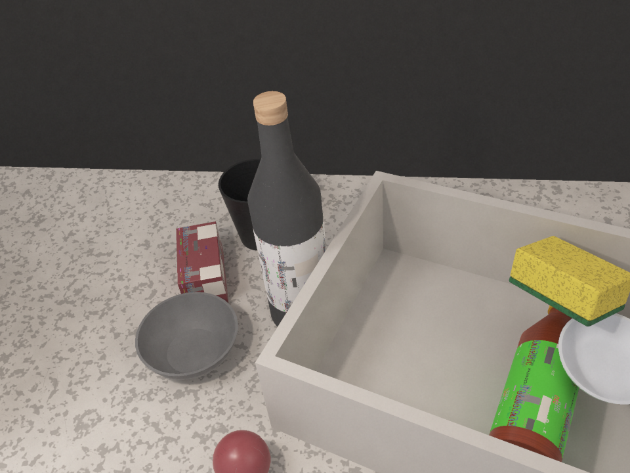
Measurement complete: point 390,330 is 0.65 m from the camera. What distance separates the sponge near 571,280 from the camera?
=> around 0.535 m
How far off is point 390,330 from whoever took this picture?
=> 0.65 m
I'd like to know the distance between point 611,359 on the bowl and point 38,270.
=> around 0.608 m
